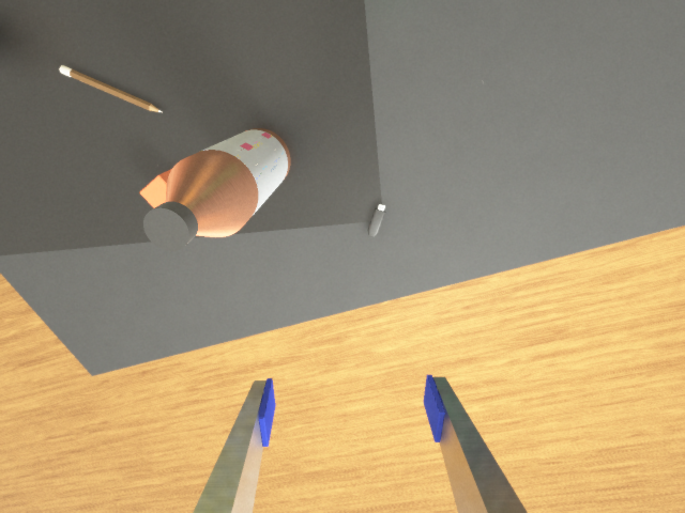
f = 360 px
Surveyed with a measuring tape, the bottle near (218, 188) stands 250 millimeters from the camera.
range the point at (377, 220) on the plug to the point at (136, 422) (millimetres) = 2306
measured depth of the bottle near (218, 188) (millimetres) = 250
